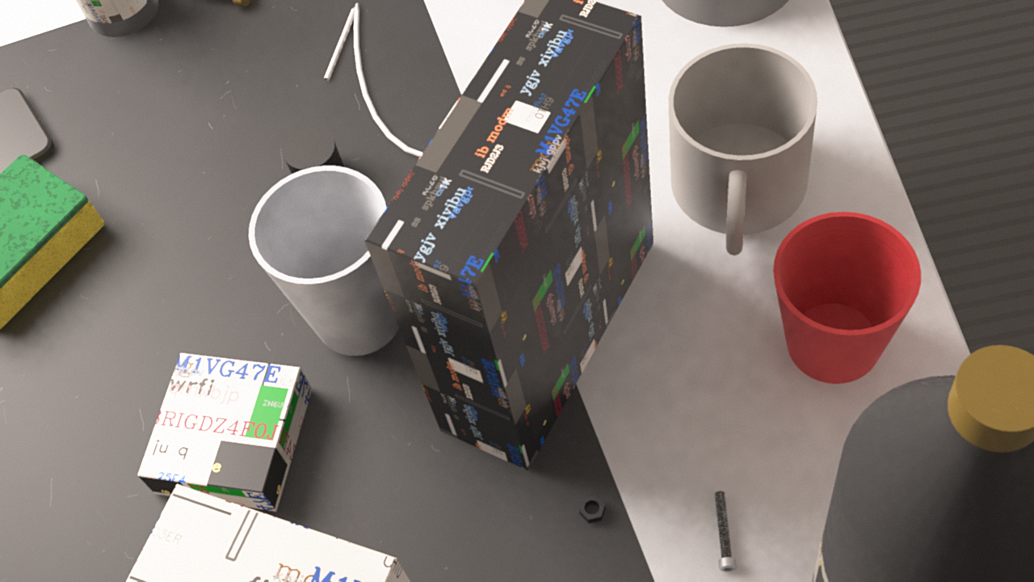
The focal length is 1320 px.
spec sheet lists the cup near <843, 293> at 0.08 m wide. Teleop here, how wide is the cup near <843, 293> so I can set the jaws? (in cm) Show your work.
Actual size: about 8.0 cm (as stated)
There's nothing to calculate: the width is 8.0 cm.
